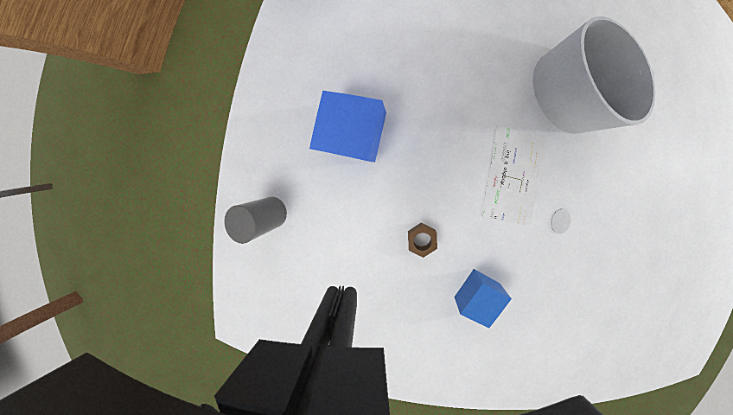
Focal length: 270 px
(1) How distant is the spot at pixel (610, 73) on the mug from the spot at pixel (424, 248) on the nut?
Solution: 26.1cm.
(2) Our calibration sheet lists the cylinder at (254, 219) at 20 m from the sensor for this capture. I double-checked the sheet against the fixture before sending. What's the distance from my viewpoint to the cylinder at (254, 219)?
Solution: 20 m can't be right. It looks like about 20cm.
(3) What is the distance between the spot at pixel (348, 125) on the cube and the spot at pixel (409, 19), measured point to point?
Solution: 13.5cm.
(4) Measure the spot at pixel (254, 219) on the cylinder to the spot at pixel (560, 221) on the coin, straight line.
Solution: 28.4cm.
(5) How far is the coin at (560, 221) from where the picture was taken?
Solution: 22.1cm.
